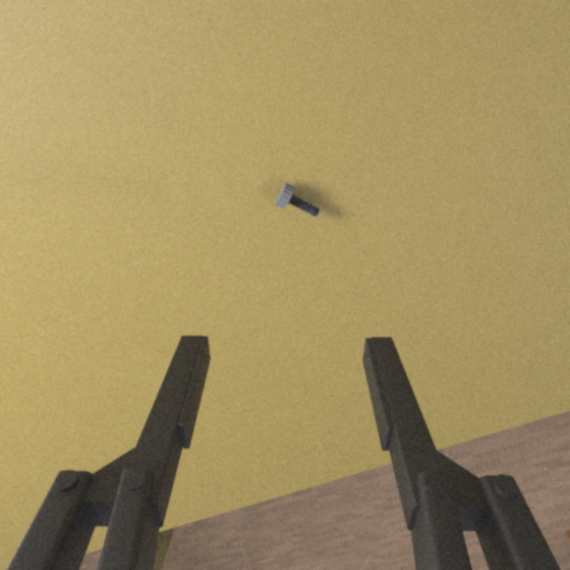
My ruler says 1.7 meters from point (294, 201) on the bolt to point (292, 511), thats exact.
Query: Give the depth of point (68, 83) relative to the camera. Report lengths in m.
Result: About 0.243 meters
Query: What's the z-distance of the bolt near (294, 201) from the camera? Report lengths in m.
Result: About 0.258 meters
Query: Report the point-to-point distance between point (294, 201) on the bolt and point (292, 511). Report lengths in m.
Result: 1.7 meters
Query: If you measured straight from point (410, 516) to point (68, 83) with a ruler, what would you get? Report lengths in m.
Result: About 0.275 meters
